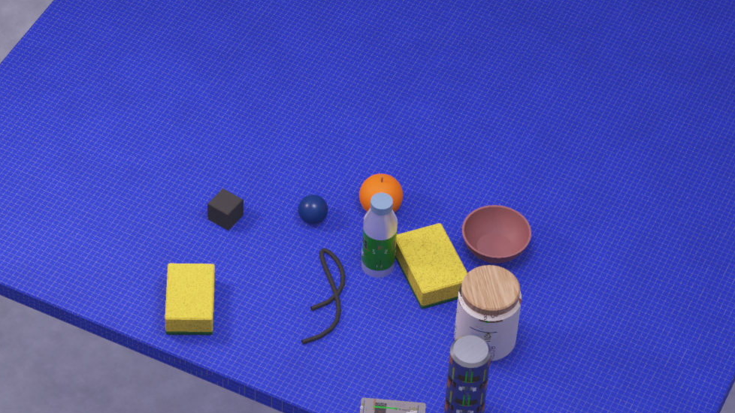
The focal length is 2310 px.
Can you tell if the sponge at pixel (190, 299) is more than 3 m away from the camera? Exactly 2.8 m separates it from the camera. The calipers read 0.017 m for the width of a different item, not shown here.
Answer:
no
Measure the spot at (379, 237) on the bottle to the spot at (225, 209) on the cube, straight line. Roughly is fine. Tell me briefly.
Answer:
I get 0.2 m.
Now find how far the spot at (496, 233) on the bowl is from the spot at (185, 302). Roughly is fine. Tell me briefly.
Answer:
I get 0.4 m.
